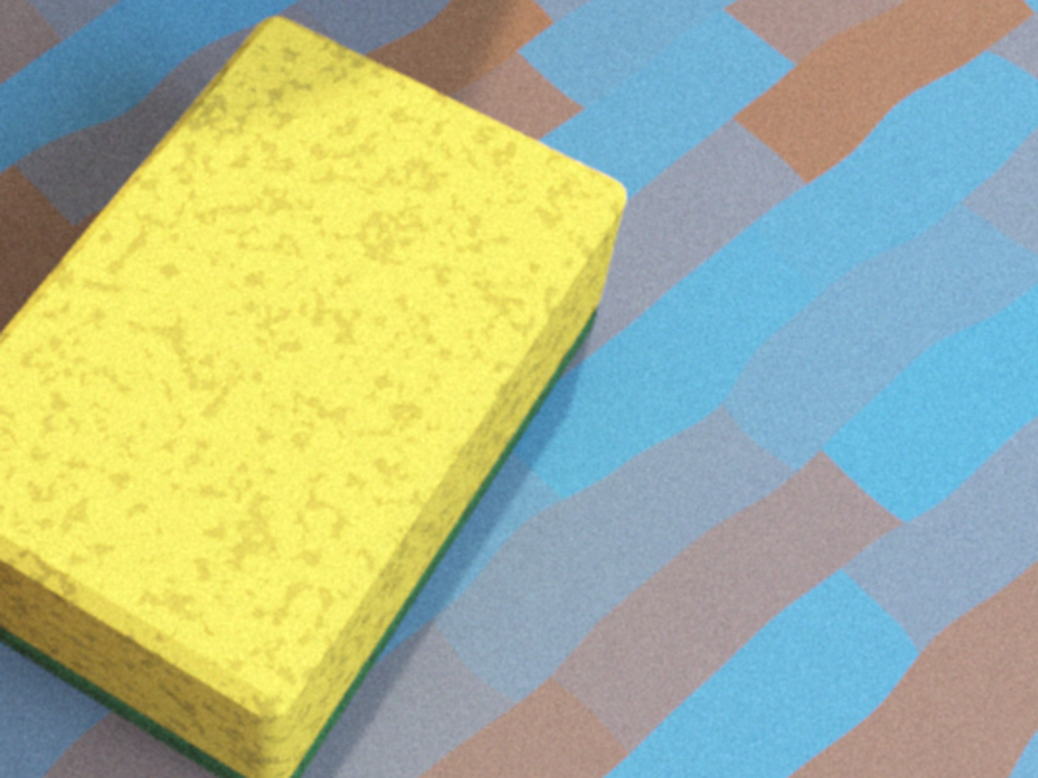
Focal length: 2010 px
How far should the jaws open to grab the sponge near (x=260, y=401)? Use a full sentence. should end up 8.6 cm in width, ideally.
The physical width of the sponge near (x=260, y=401) comes out to 6.3 cm.

